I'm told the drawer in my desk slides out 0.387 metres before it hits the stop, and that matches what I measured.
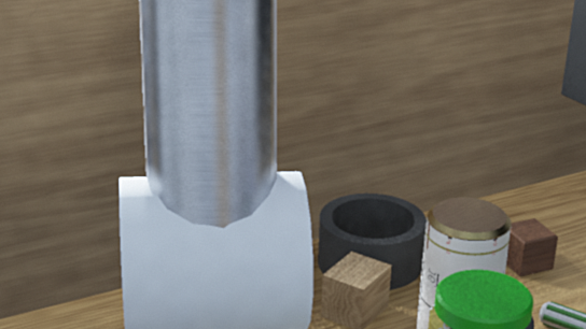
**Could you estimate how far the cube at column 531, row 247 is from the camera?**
1.001 metres

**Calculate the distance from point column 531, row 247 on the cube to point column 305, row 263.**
0.425 metres

